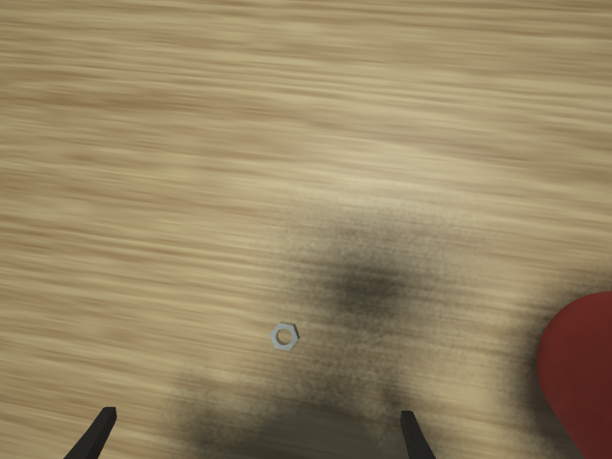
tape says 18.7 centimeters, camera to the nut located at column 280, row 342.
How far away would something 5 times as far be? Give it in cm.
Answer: Going by the figure you gave, it's 93.5 centimeters.
